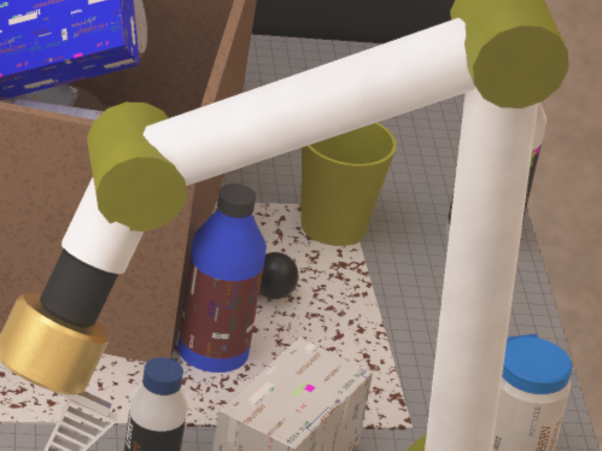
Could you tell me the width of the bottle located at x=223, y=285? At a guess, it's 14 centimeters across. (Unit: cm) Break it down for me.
Distance ≈ 200.8 cm
Endpoints: (188, 272), (259, 283)
Span in pixels = √((259 - 188)² + (283 - 272)²) = 72 px
Focal length ≈ 2470 px
Physical span = distance × span in pixels / focal length = 200.8 × 72 / 2470 = 5.9 cm
